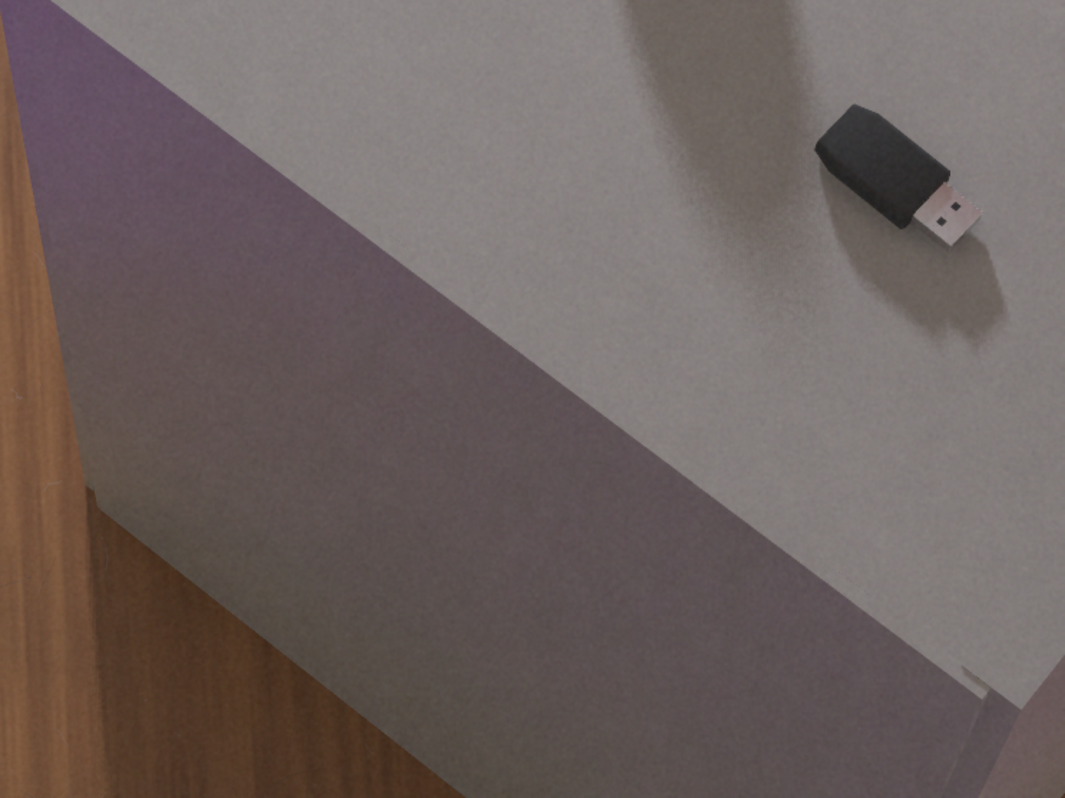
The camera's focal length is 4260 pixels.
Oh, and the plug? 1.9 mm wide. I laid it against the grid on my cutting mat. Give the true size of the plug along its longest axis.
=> Approx. 4.1 cm.
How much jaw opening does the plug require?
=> About 1.9 cm, going by the photo. Is 1.9 mm a typo?
